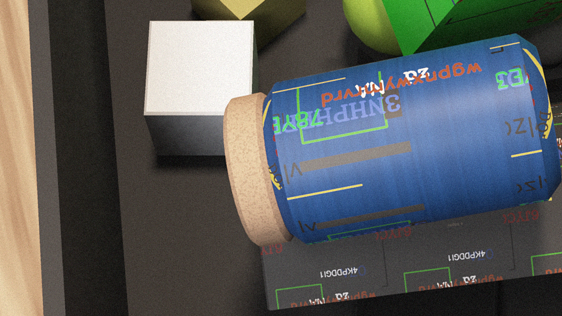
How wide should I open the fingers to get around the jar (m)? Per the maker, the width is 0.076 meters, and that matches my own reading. 0.076
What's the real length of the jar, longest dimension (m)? 0.143
